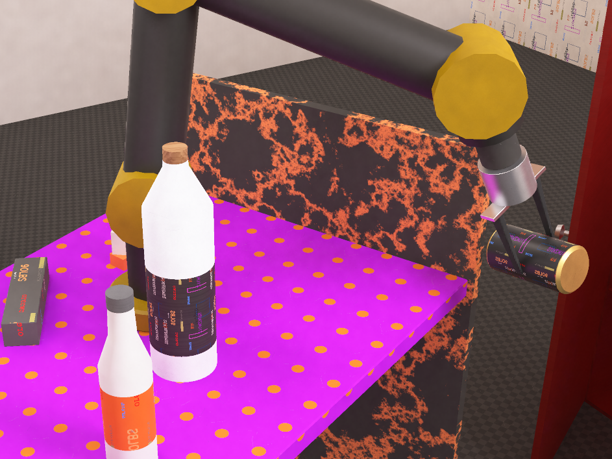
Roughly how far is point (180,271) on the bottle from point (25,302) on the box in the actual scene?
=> About 0.3 m
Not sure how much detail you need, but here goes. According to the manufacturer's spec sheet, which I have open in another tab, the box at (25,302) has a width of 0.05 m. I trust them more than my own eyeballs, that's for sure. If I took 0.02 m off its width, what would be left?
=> 0.03 m
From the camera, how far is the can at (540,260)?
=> About 1.23 m
